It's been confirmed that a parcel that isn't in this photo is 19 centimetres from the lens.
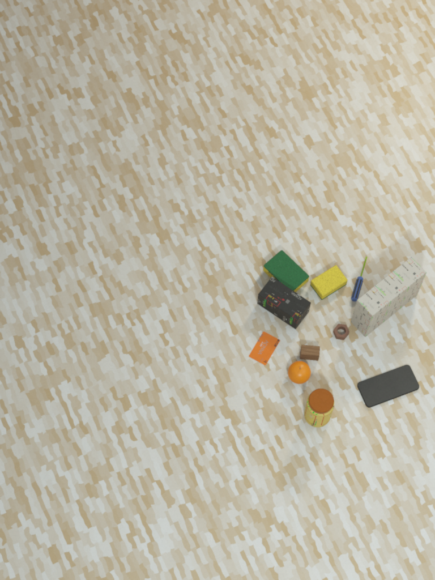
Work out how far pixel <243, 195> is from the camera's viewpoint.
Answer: The depth is 347 centimetres.
